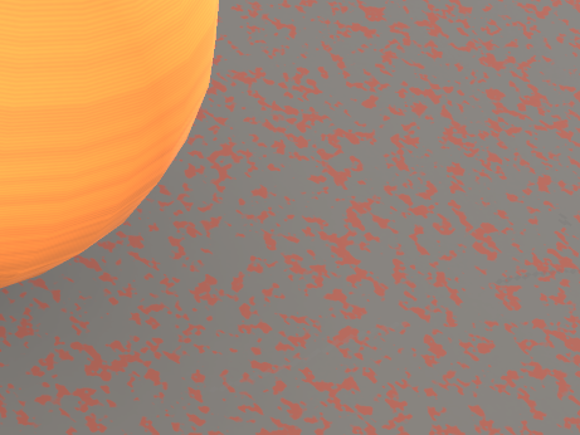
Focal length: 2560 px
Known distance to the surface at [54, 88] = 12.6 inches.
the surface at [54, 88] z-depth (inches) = 12.6
